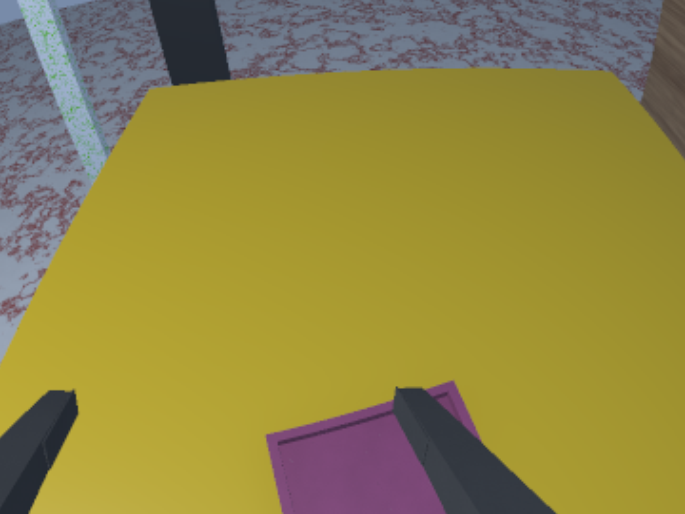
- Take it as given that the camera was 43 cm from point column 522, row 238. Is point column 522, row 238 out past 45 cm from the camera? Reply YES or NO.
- NO
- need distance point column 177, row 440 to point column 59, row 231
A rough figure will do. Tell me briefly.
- Straight line: 148 cm.
